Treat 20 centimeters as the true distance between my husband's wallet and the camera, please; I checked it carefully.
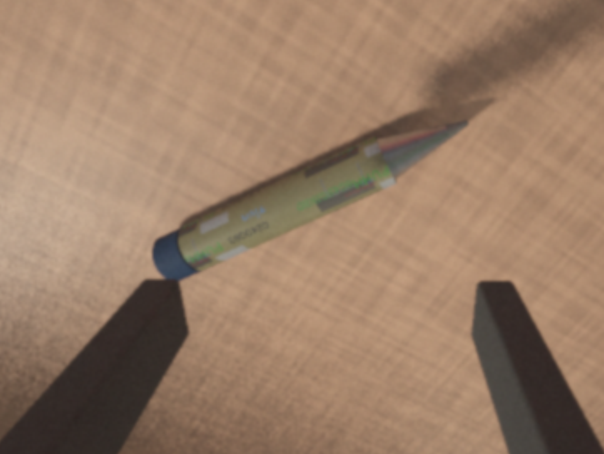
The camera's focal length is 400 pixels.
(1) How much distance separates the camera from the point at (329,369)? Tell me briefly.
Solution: About 19.6 centimeters.
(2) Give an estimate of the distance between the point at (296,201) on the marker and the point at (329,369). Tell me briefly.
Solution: Straight line: 9.5 centimeters.
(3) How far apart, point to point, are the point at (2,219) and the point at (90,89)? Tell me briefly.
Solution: 6.6 centimeters
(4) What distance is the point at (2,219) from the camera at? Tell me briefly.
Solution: 17.7 centimeters from the camera.
